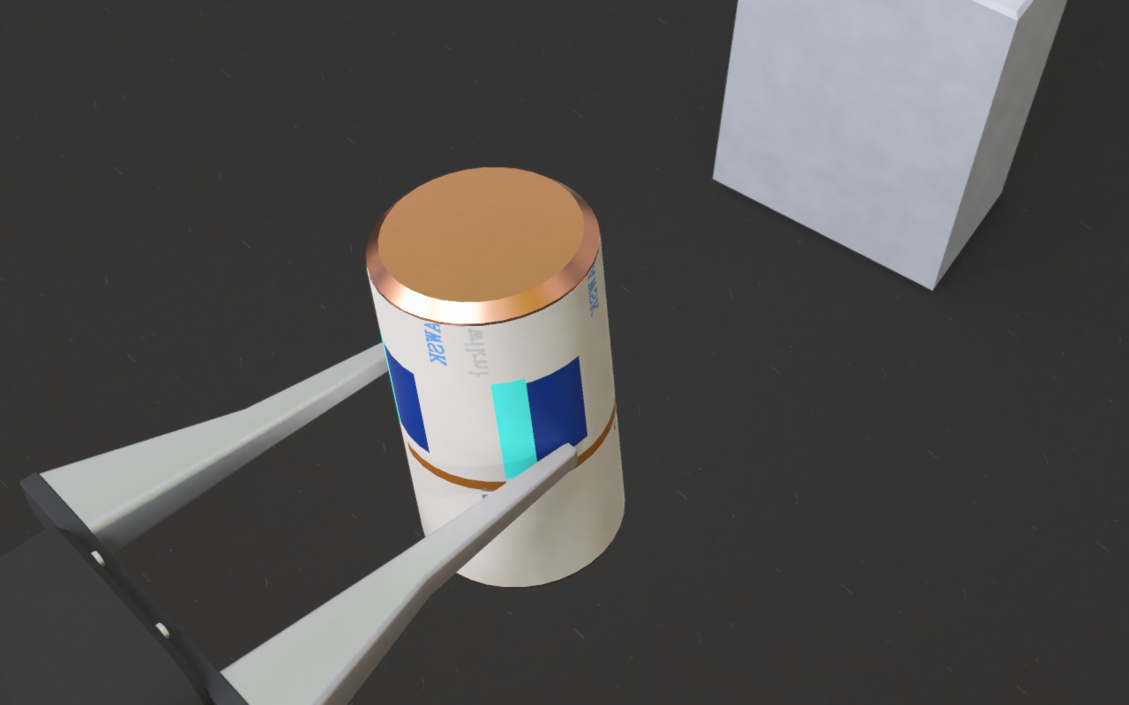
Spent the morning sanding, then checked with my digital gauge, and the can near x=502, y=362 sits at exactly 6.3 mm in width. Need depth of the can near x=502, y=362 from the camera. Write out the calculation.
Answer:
6.3 mm can't be right, so I'll go by the picture.
Physical size ~ 6.3 cm
Endpoints: (395, 399), (610, 356)
Size in the image = sqrt((610 - 395)**2 + (399 - 356)**2) = 219 px
Focal length ~ 1800 px
Distance from the camera = focal length * physical size / size in the image = 1800 * 6.3 / 219 = 51.8 cm
